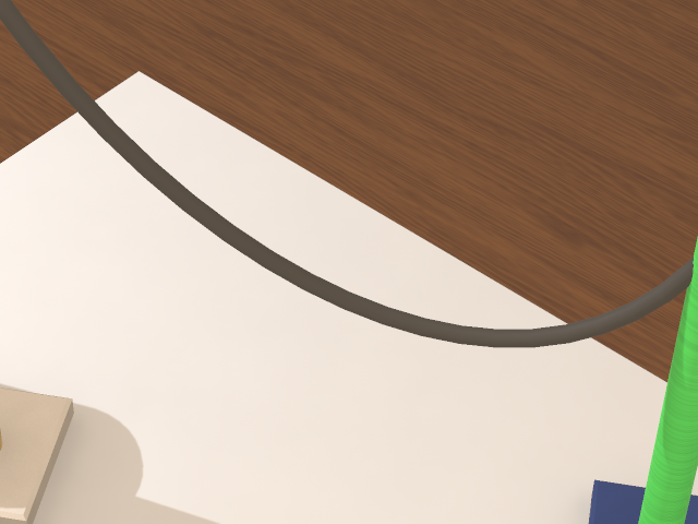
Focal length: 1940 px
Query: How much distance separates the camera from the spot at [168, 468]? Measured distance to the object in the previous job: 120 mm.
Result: 972 mm.
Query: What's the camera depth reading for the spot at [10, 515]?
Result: 931 mm.
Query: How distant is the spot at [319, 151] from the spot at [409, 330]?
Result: 1360 mm.
